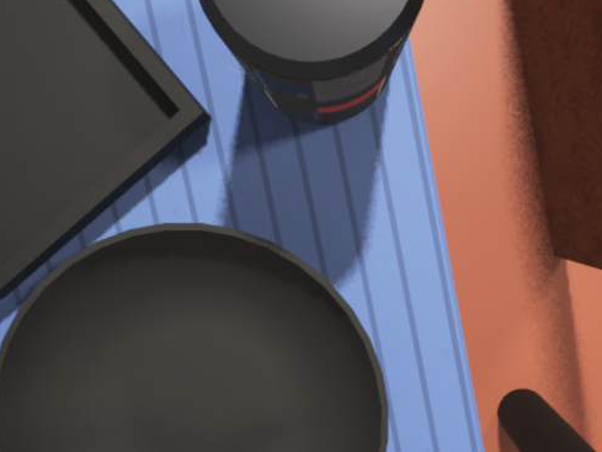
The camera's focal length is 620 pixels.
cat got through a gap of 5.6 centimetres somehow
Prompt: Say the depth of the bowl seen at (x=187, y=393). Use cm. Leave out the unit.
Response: 29.7

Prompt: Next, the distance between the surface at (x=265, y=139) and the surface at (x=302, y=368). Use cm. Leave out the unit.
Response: 10.9

